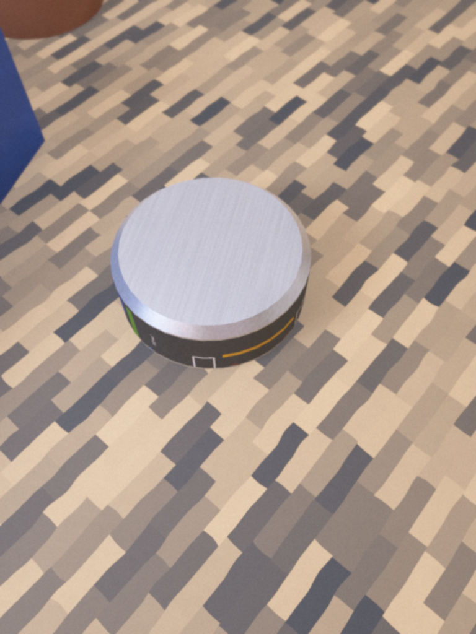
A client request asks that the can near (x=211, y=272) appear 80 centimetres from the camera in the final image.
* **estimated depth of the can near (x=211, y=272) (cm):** 22.3
